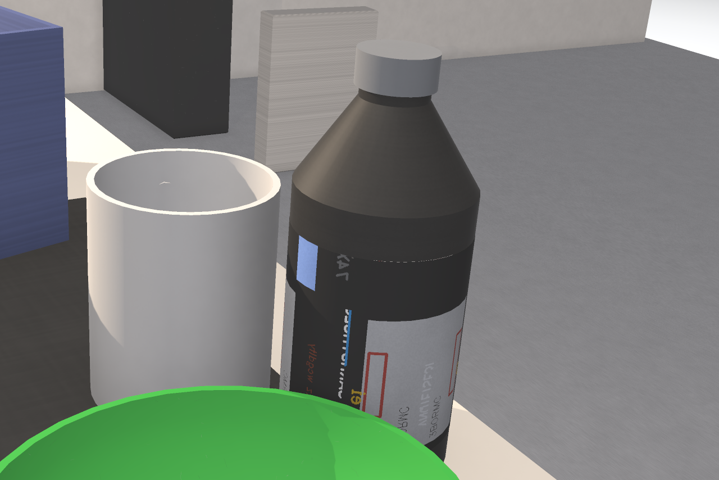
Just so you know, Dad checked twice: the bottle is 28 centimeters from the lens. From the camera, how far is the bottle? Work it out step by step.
Depth ≈ 28.0 cm, as given
Answer: 28.0 cm
